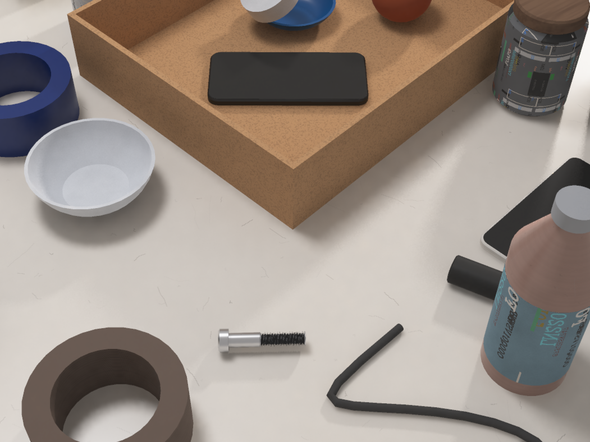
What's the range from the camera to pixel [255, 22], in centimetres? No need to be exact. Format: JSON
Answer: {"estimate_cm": 100}
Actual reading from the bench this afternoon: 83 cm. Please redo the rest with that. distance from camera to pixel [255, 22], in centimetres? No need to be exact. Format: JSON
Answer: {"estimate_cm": 83}
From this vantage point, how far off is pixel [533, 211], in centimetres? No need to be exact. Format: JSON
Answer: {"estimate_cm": 67}
